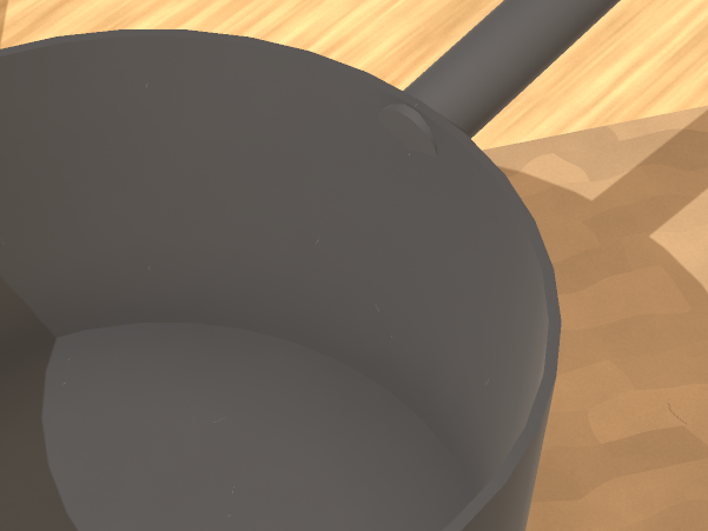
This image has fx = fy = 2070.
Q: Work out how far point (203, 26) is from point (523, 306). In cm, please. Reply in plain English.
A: Looks like 26 cm.
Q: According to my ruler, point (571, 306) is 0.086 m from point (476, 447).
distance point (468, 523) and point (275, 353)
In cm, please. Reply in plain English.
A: 18.9 cm
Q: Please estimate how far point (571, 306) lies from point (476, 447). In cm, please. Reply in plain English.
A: You said it's 8.6 cm.
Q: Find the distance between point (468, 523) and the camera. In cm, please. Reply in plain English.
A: That's 44.7 cm.
